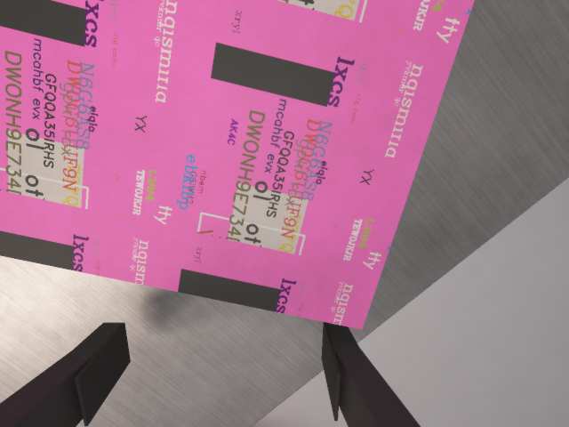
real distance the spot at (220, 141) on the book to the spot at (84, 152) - 0.05 m.
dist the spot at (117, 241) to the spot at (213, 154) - 0.05 m.
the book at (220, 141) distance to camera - 0.1 m.
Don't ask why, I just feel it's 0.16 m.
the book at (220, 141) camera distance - 0.1 m.
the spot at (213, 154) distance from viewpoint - 0.1 m.
